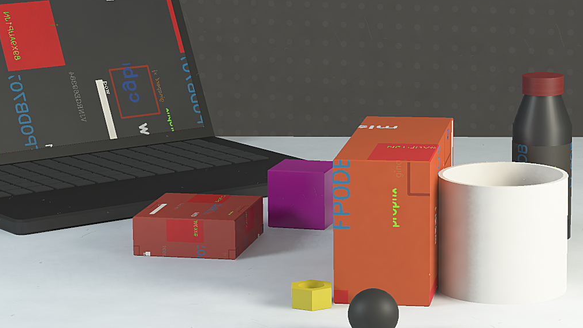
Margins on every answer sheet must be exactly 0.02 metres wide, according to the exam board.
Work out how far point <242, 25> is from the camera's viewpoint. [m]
4.01
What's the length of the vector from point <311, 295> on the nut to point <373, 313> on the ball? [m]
0.09
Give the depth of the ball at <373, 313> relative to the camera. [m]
1.28
